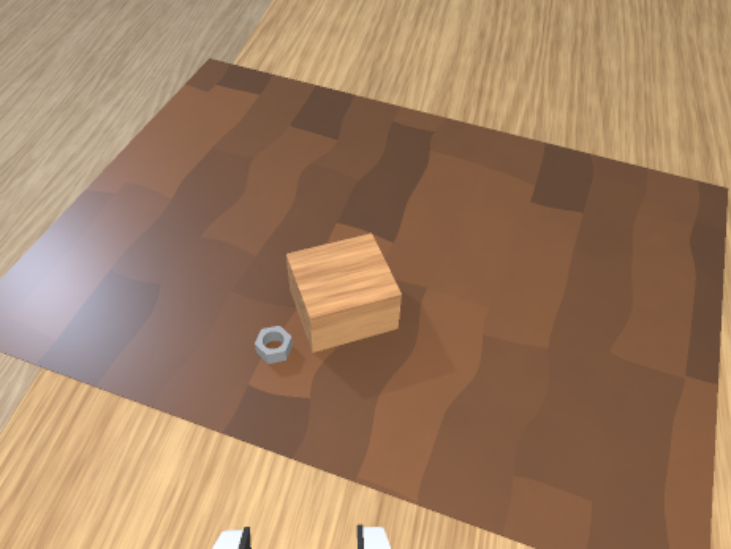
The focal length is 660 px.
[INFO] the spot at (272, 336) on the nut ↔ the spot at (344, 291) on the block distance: 5.4 centimetres
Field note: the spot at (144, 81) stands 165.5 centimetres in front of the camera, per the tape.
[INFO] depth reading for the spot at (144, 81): 165.5 centimetres
